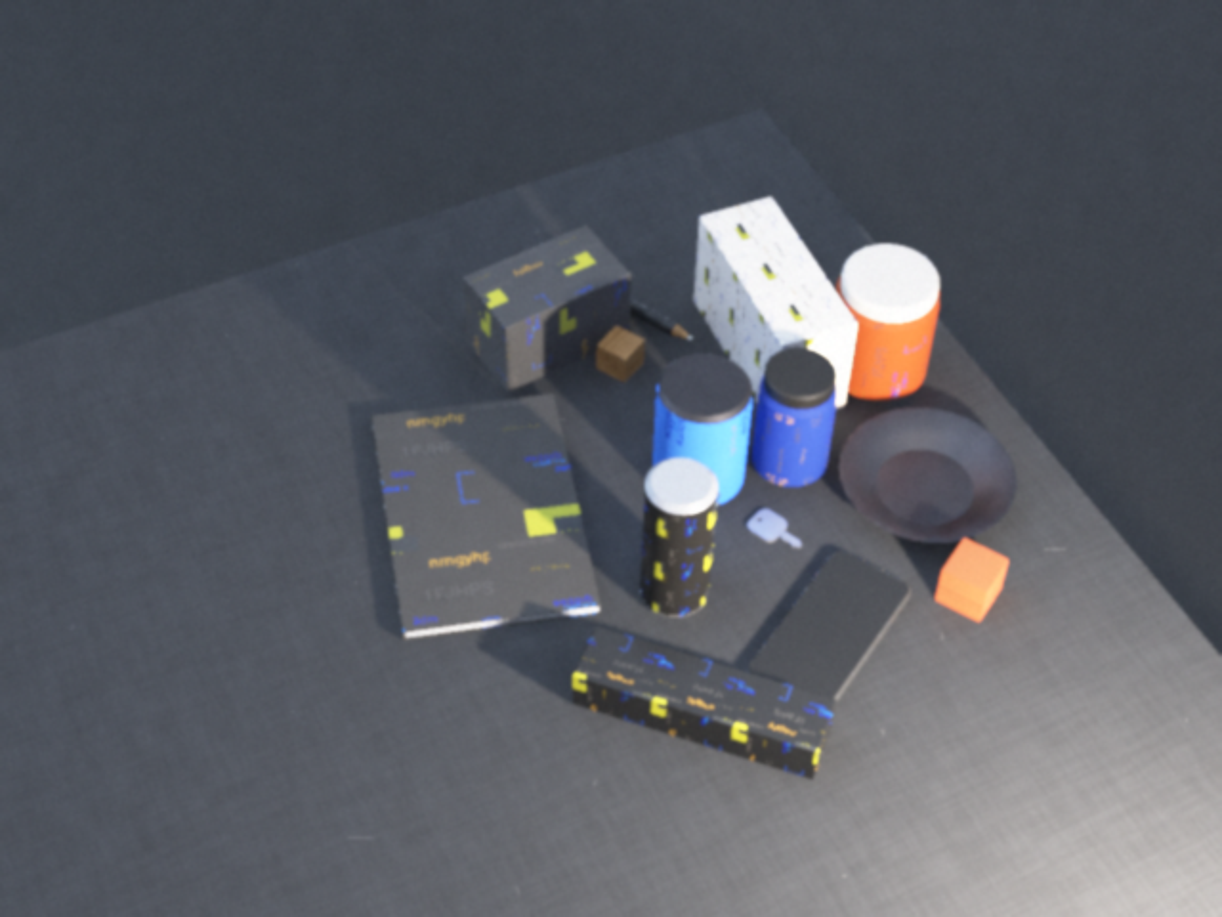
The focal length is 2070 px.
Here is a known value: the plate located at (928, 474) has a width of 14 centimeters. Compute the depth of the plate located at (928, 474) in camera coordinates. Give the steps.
True span ~ 14.0 cm (your figure)
Endpoints: (841, 474), (1014, 474)
Apparent span = 1014 - 841 = 173 px
Depth = focal length * true span / apparent span = 2070 * 14.0 / 173 = 167.5 cm
